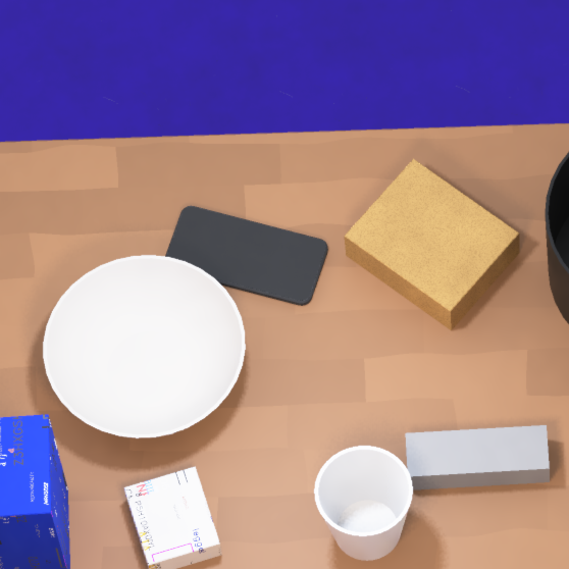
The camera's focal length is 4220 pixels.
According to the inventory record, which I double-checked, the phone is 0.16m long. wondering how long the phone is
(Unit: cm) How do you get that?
Physical size ≈ 16.0 cm (as stated)
Answer: 16.0 cm
